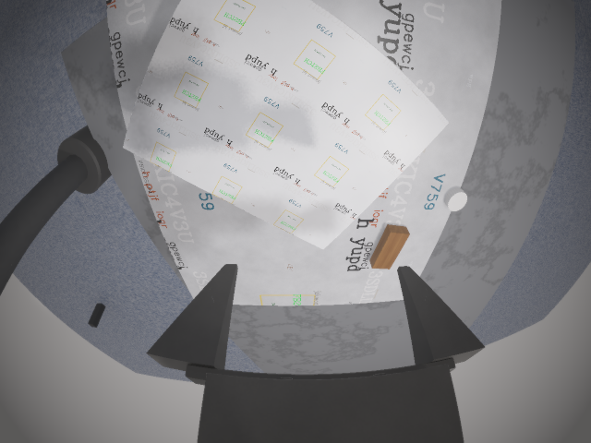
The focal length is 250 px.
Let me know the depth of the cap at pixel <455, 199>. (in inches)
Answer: Its depth is about 12 inches.
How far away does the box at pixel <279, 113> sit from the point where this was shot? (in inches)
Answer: It's about 6.9 inches away.
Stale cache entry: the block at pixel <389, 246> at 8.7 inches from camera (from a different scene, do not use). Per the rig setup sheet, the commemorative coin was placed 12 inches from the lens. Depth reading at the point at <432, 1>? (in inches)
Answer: Depth: 6.3 inches.
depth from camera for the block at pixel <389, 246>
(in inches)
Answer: About 13.8 inches from the camera.
